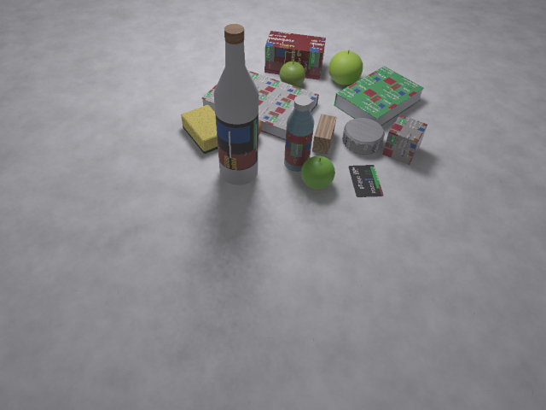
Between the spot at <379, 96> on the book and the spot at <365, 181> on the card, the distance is 24.4 cm.
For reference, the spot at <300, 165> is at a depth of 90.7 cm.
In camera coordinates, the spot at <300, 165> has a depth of 90.7 cm.
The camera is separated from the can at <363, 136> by 94.3 cm.
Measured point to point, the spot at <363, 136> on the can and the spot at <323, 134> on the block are 8.3 cm apart.
